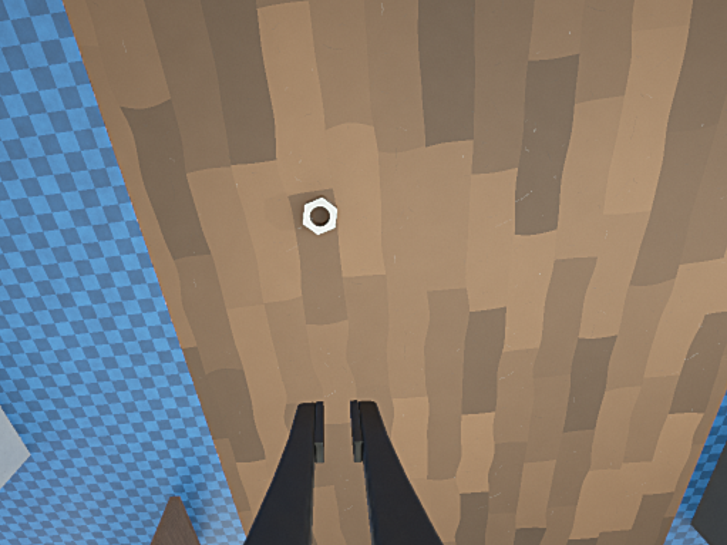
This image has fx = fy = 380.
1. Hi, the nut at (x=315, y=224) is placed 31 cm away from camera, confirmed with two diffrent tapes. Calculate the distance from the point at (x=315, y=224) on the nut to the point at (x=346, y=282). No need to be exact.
around 6 cm
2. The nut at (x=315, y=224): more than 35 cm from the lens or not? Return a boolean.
false
